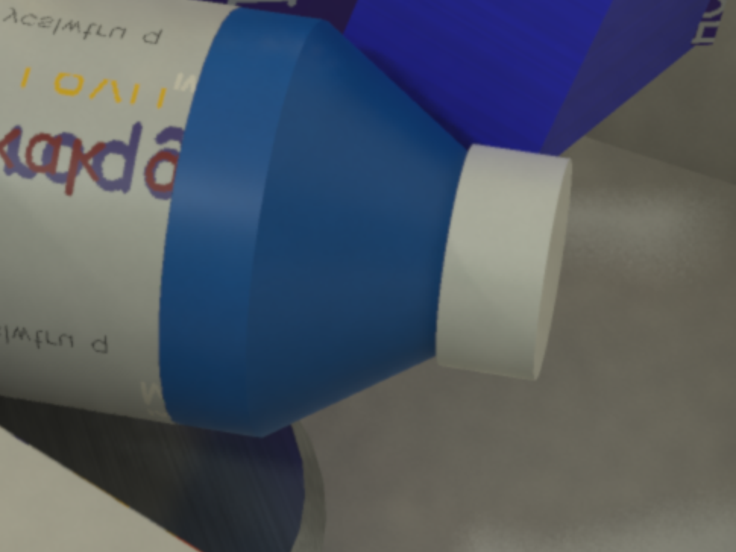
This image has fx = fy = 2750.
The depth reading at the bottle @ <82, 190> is 34.7 cm.
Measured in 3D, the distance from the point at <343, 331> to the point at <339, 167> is 2.1 cm.
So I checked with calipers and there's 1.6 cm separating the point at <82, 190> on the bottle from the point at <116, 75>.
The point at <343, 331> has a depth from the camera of 35.5 cm.
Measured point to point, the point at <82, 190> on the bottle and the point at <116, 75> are 1.6 cm apart.
